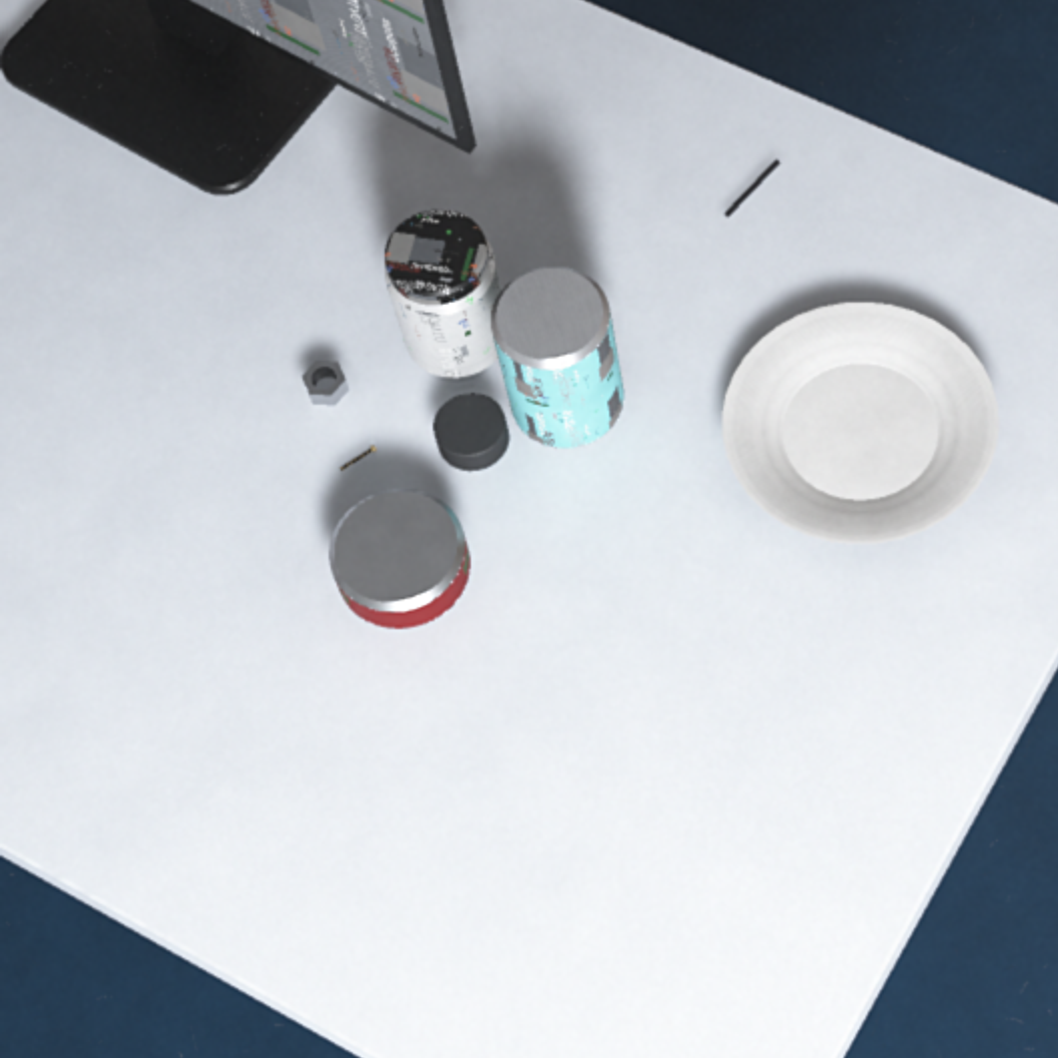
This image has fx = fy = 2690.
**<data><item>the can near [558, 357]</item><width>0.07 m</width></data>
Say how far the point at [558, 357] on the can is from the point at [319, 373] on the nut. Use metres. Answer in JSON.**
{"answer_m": 0.2}

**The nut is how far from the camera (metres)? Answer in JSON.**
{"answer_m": 1.72}

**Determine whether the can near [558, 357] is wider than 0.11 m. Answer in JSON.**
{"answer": false}

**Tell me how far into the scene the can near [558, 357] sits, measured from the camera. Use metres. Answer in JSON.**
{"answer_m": 1.6}

